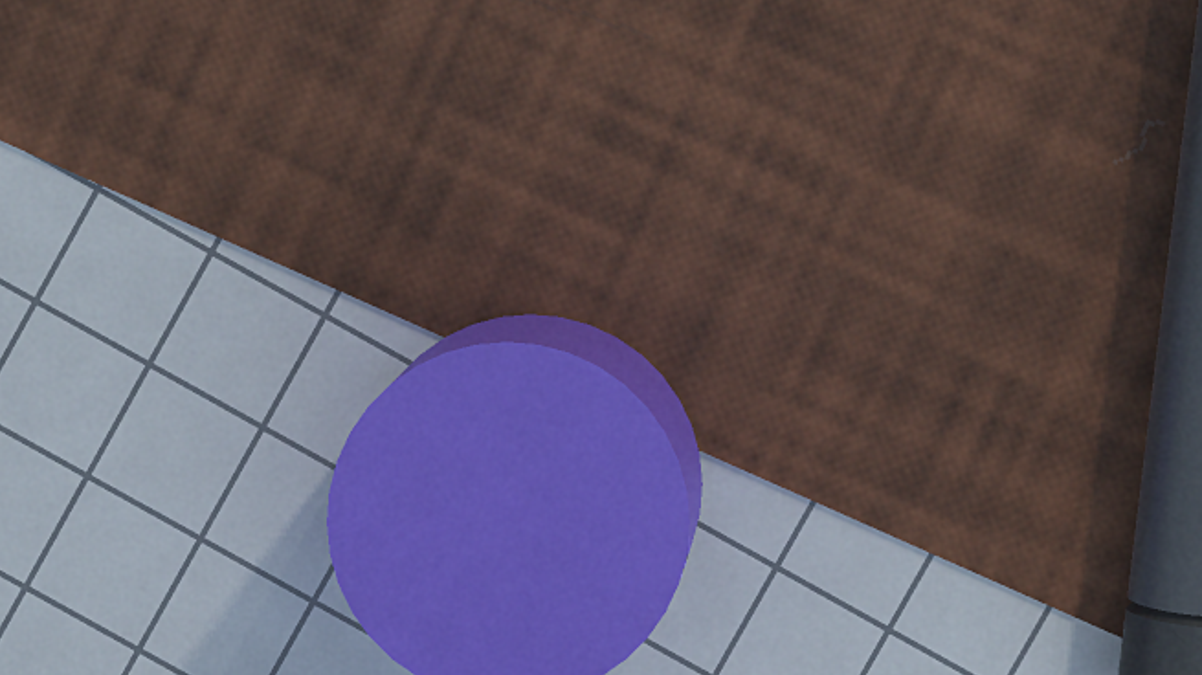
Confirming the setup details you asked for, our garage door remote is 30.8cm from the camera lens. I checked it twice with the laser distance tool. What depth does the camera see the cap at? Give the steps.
Real size ≈ 3.4 cm
Endpoints: (382, 647), (658, 371)
Apparent size = √((658 - 382)² + (647 - 371)²) = 390 px
Focal length ≈ 4060 px
Distance from the camera = focal length · real size / apparent size = 4060 · 3.4 / 390 = 35.4 cm
